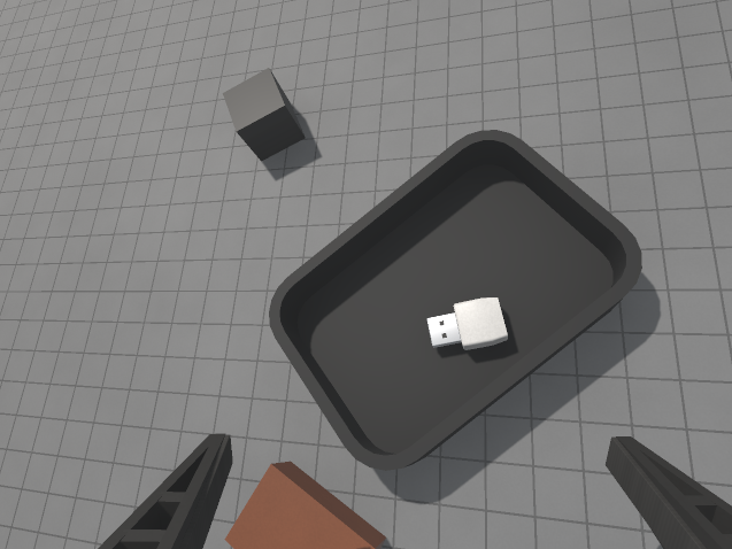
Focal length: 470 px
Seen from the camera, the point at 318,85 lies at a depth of 0.27 m.
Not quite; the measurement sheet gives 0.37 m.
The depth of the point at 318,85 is 0.37 m.
